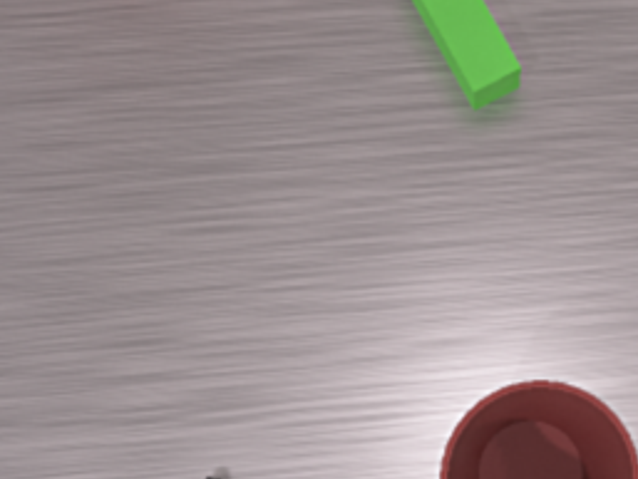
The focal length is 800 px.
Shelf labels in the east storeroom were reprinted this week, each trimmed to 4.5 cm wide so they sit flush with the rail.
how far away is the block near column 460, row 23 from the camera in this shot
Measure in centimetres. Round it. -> 41 cm.
